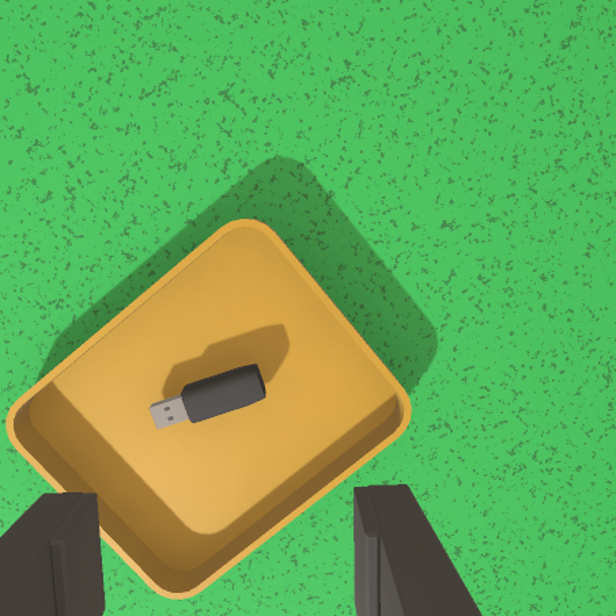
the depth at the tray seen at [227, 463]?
Around 0.21 m.
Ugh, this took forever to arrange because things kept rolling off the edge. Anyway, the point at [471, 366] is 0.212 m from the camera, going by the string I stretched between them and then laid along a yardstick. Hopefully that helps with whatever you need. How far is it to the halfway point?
0.106 m.
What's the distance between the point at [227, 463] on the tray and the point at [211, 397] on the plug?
Around 0.031 m.
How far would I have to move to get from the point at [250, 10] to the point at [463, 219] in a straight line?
Around 0.098 m.
